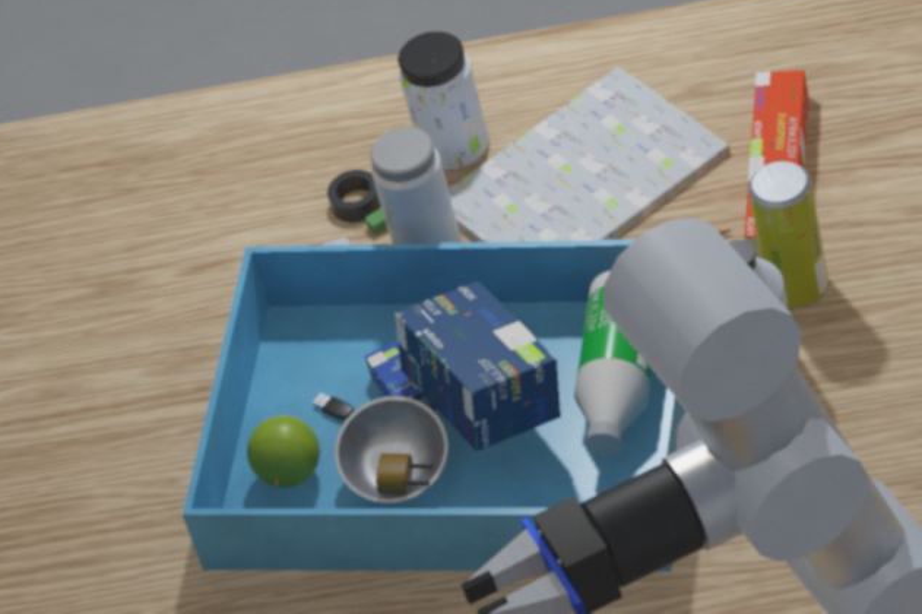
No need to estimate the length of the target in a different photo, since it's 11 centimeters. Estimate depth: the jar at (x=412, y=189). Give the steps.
Real size: about 10.4 cm
Endpoints: (395, 128), (426, 241)
Apparent size = sqrt((426 - 395)^2 + (241 - 128)^2) = 117 px
Focal length: about 3940 px
Depth = focal length * real size / apparent size = 3940 * 10.4 / 117 = 350.2 cm
